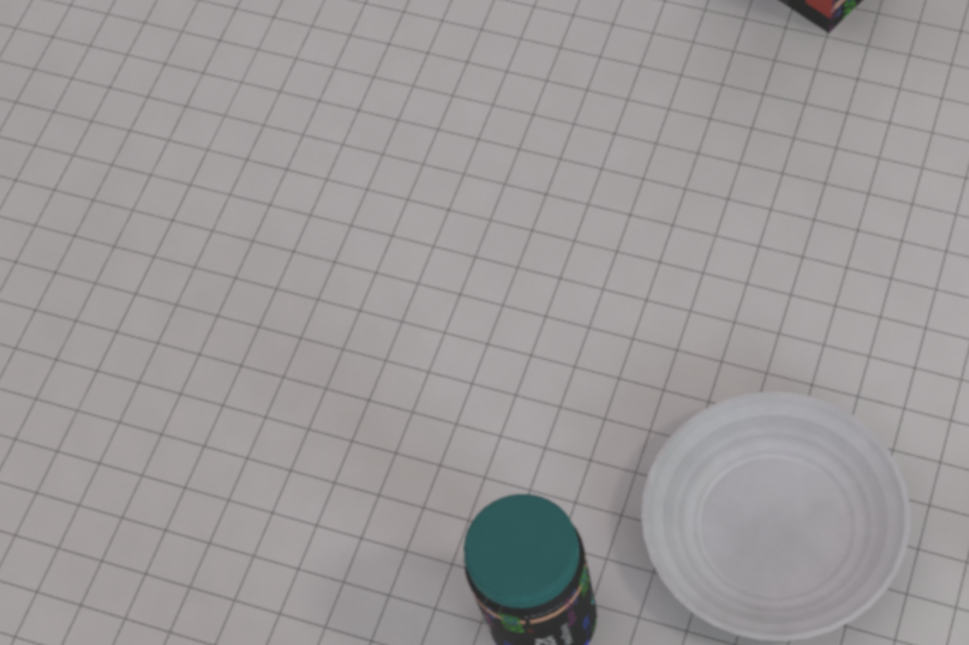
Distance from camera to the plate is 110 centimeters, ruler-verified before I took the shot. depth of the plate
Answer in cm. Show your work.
Distance ≈ 110.0 cm (as stated)
So the depth is 110.0 cm.
